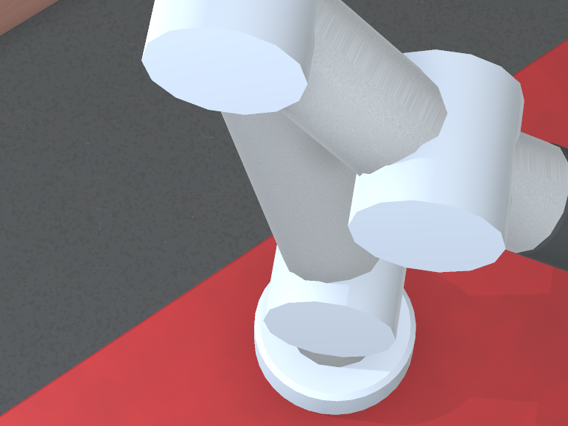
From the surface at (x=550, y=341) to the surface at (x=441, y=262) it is 354 mm.
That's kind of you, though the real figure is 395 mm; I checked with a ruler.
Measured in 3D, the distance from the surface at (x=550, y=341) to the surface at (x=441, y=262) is 395 mm.
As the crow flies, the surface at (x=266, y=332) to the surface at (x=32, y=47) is 1451 mm.
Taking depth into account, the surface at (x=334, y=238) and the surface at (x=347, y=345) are 139 mm apart.
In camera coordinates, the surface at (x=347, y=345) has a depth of 1549 mm.
